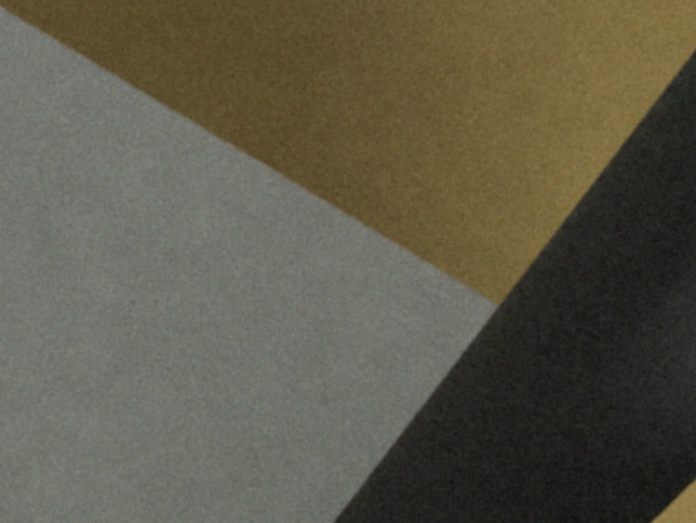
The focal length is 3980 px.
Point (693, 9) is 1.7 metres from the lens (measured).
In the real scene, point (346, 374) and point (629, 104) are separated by 0.8 metres, point to point.
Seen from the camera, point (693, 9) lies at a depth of 1.7 metres.
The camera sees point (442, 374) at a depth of 0.9 metres.
